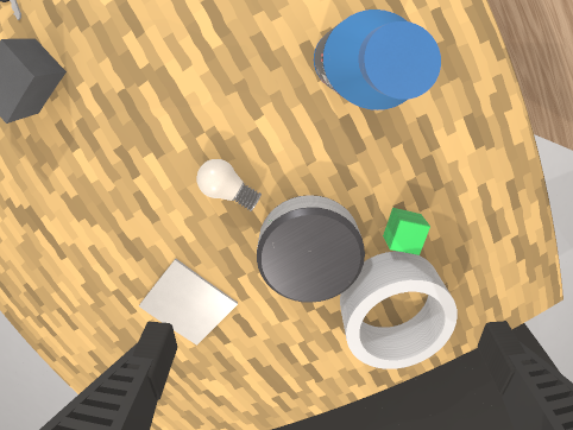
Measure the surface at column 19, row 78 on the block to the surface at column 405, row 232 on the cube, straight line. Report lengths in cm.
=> 32.1 centimetres
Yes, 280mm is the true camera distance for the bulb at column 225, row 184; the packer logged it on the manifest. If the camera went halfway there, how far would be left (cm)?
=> 14 centimetres
